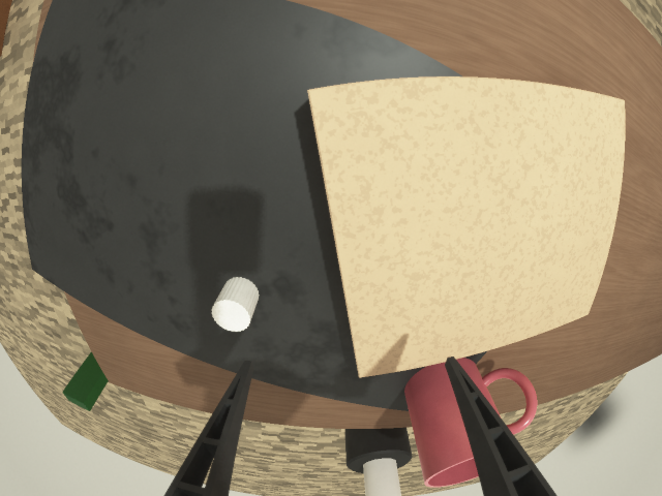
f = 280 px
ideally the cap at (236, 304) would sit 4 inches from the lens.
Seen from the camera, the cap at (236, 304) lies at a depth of 6 inches.
